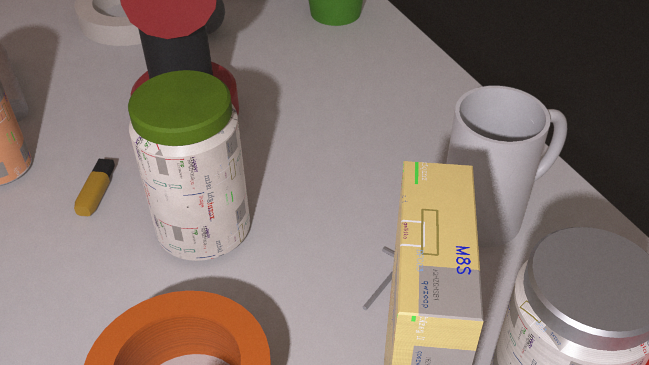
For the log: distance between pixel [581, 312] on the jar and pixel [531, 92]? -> 203 cm
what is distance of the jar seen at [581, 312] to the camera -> 32 cm
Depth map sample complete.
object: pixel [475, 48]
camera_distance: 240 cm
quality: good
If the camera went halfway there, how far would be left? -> 120 cm
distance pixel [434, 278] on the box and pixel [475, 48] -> 223 cm
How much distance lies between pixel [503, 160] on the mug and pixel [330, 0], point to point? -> 35 cm
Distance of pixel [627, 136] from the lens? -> 205 cm
